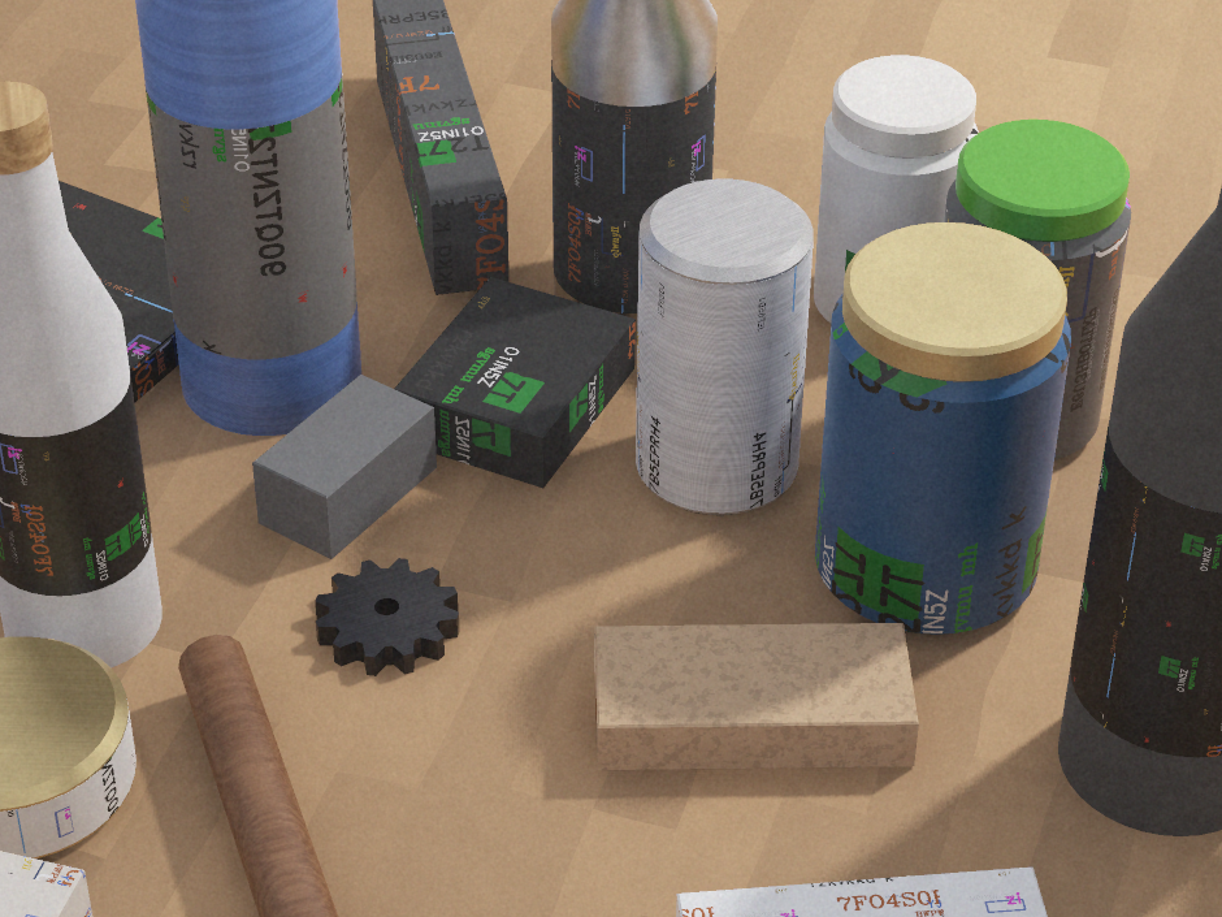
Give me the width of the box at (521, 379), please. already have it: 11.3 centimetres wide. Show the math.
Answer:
Actual span ~ 11.3 cm (given)
So the width is 11.3 cm.
